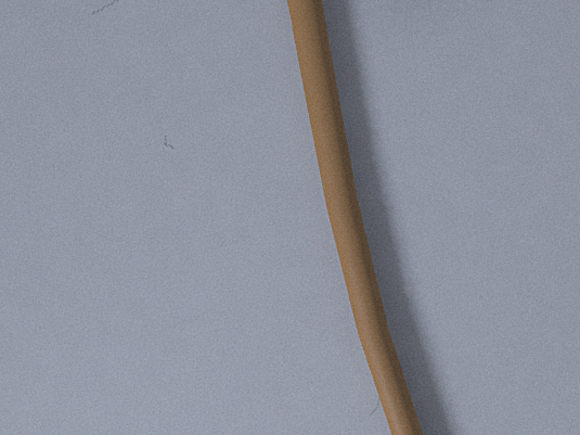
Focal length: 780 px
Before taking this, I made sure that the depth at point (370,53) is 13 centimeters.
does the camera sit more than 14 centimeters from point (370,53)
No.

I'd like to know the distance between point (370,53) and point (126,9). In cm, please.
4.1 centimeters.

